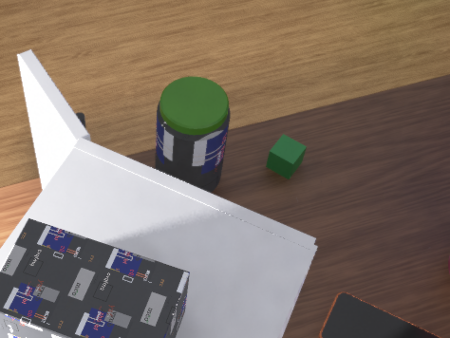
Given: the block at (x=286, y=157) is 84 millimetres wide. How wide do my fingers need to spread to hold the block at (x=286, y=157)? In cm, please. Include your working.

Physical size = 8.4 cm (as stated)
So the width is 8.4 cm.
